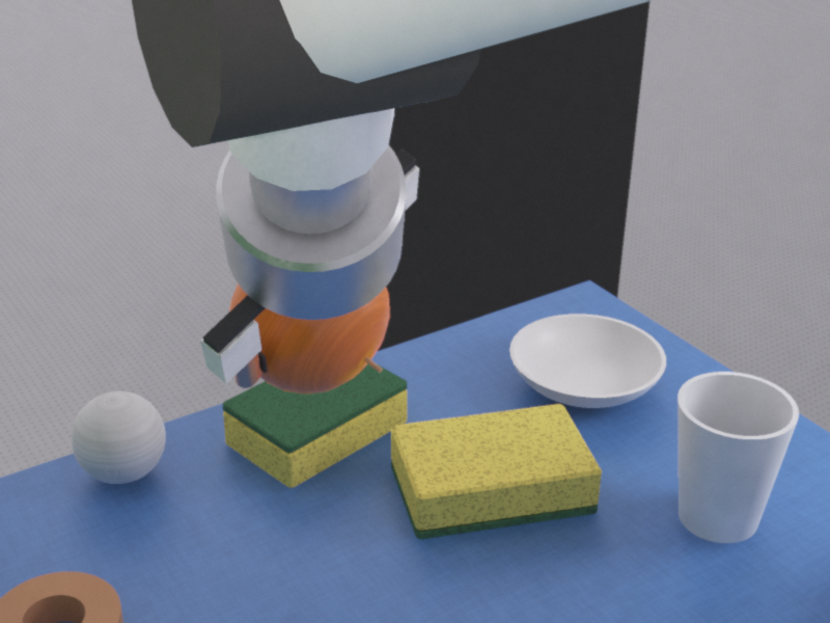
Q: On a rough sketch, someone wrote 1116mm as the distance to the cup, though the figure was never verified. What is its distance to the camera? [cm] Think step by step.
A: Actual size ≈ 9.9 cm
Edges: (738, 373), (738, 541)
Size in the image = 541 - 373 = 168 px
Focal length ≈ 1230 px
Distance = focal length × actual size / size in the image = 1230 × 9.9 / 168 = 72.5 cm
